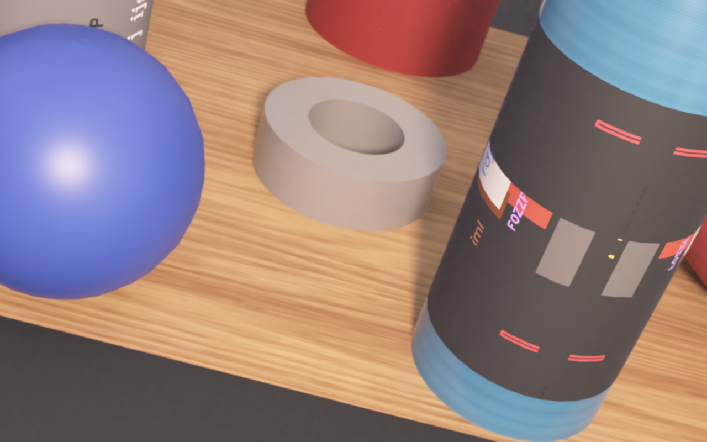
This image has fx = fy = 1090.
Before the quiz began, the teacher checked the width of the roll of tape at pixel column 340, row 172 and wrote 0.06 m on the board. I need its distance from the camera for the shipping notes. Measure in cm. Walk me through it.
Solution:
Physical size ≈ 6.0 cm (given)
Edges: (259, 125), (435, 184)
Size in the image = sqrt((435 - 259)^2 + (184 - 125)^2) = 186 px
Depth = focal length * physical size / size in the image = 1090 * 6.0 / 186 = 35.2 cm
